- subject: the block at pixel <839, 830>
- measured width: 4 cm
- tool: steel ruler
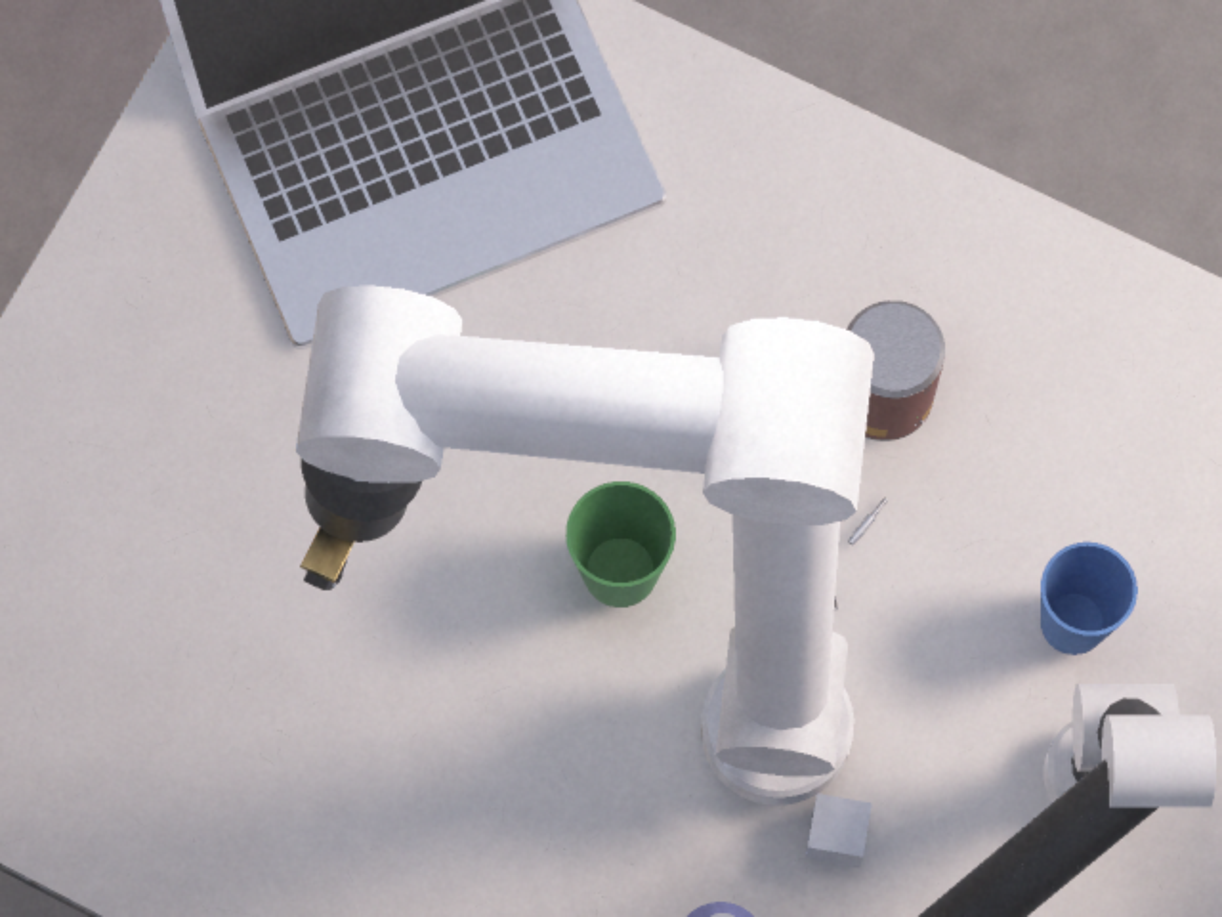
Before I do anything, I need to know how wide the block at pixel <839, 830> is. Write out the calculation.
True size = 4.0 cm (your figure)
So the width is 4.0 cm.
